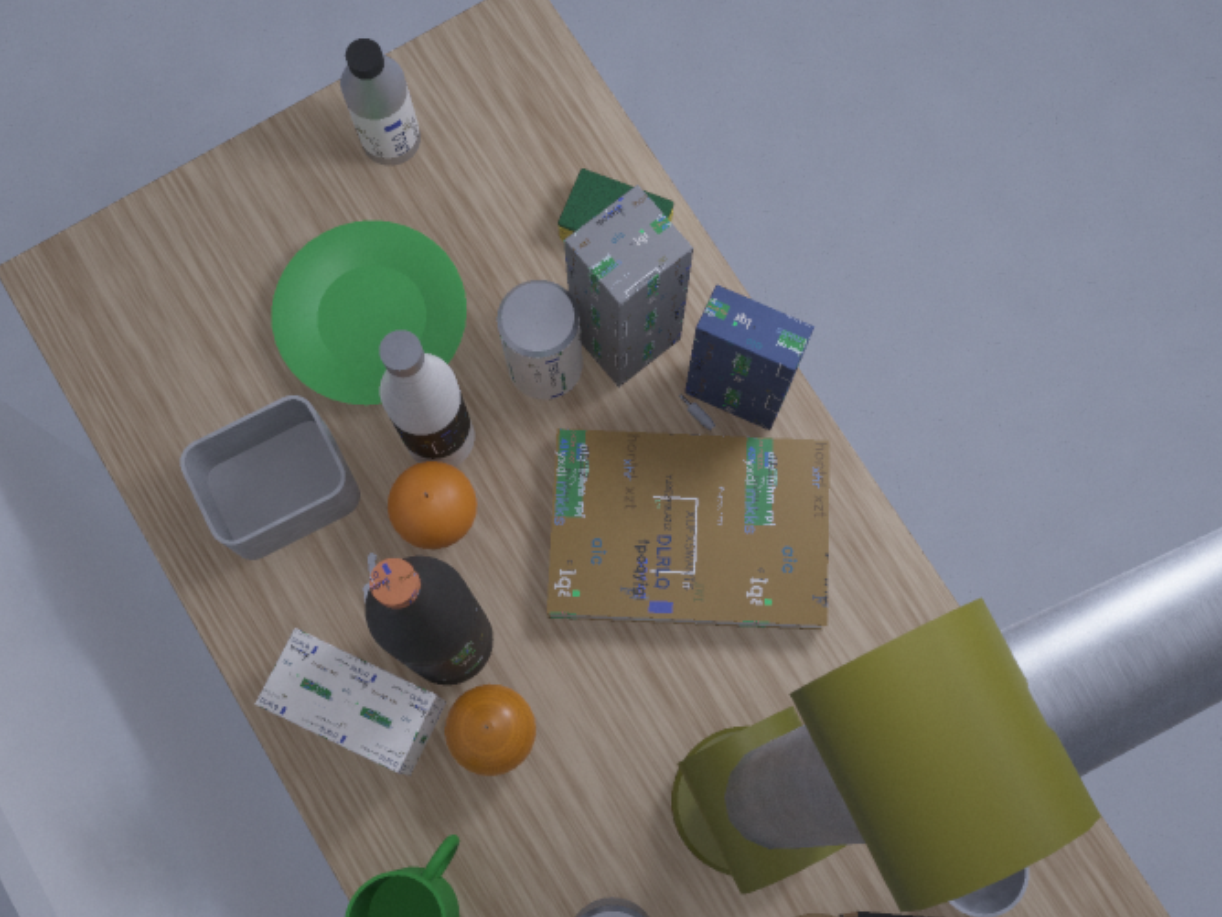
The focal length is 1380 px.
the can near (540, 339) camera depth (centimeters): 109.8
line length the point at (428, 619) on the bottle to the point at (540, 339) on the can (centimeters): 27
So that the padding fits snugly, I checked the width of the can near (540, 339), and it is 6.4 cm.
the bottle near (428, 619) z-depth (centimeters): 94.4
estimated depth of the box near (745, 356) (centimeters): 106.4
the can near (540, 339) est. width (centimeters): 6.4
